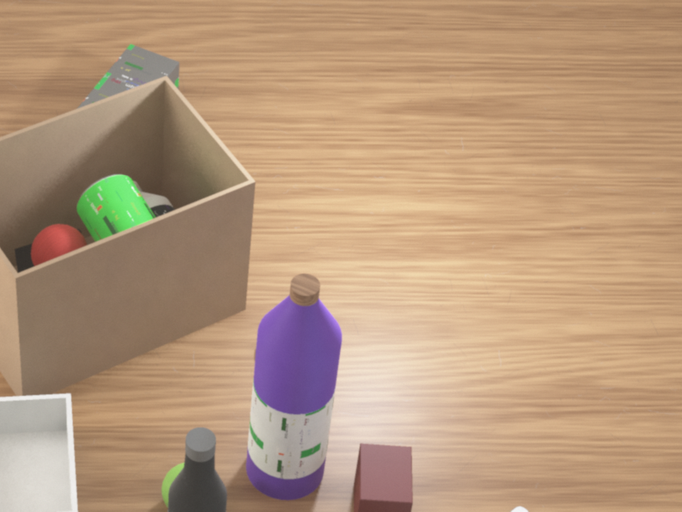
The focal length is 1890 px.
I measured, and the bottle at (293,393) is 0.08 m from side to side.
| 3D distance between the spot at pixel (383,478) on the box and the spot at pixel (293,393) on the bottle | 0.14 m |
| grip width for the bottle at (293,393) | 0.08 m |
